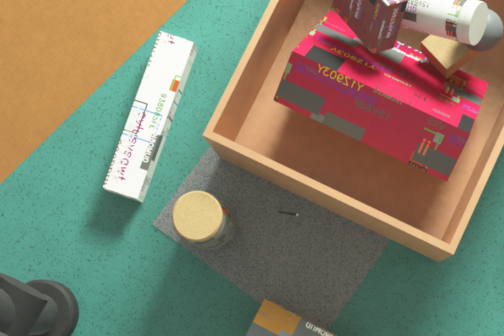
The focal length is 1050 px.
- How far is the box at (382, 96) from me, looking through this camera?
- ~1147 millimeters
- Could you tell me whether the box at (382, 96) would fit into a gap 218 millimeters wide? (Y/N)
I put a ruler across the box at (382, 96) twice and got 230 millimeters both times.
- N
